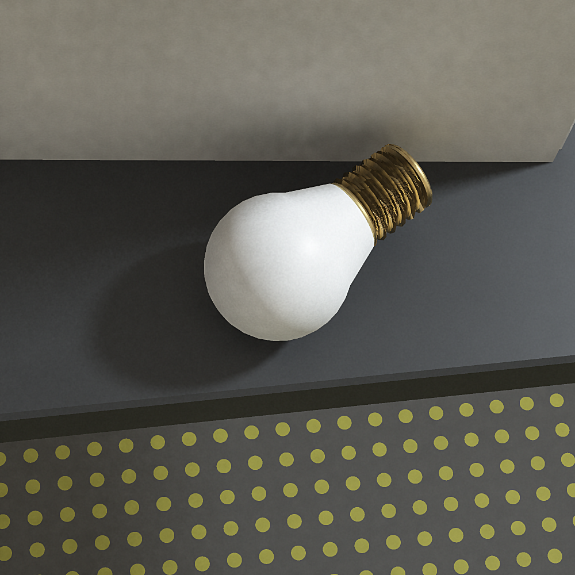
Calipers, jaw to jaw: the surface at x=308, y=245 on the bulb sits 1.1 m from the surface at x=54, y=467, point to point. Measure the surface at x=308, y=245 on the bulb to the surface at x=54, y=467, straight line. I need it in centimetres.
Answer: 110 cm
